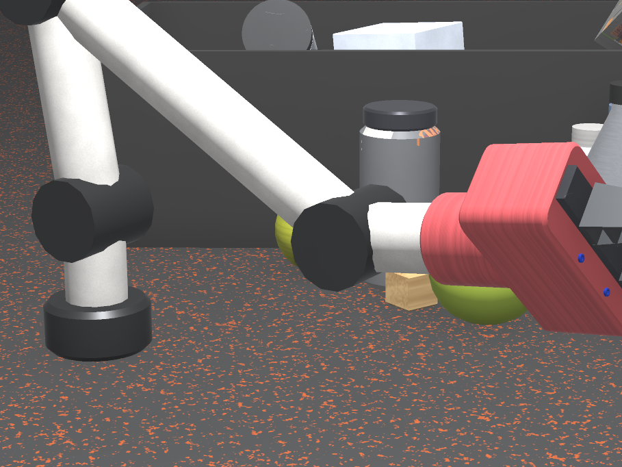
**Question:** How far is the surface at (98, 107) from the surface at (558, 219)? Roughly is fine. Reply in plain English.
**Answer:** Straight-line distance, the surface at (98, 107) to the surface at (558, 219): 35 cm.

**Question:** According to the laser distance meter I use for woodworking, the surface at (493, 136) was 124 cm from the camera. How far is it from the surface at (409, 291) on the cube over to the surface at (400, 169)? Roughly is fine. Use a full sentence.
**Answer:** The distance from the surface at (409, 291) on the cube to the surface at (400, 169) is 9 cm.

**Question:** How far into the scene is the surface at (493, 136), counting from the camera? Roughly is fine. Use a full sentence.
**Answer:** The camera sees the surface at (493, 136) at a depth of 124 cm.

